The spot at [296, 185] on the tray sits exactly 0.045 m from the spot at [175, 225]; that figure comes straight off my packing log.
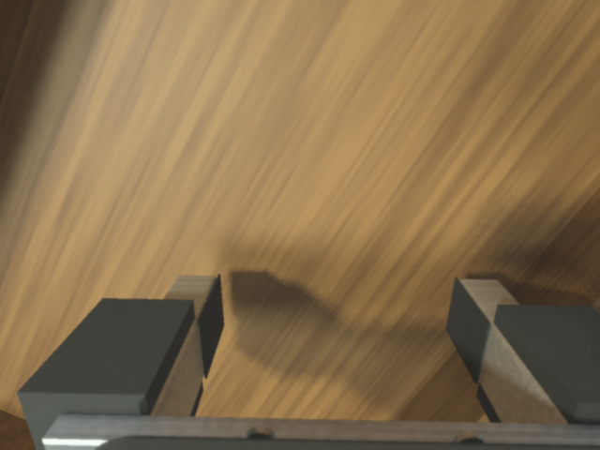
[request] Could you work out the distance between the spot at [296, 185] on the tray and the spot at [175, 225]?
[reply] The answer is 0.045 m.
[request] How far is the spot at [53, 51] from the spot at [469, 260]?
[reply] It comes to 0.153 m.
